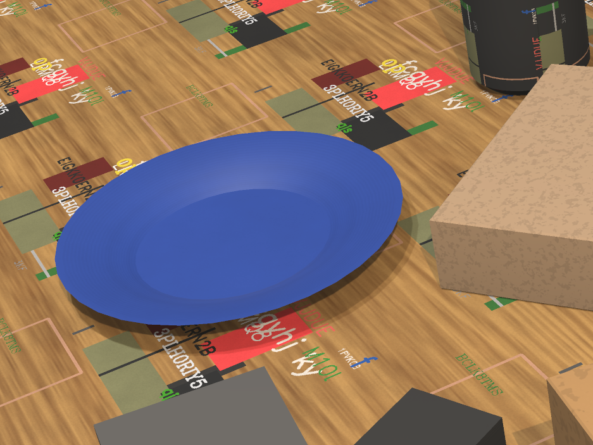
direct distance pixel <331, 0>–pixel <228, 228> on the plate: 0.266 m
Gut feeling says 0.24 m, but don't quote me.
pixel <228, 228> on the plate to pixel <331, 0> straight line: 0.266 m
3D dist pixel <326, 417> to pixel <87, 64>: 0.412 m
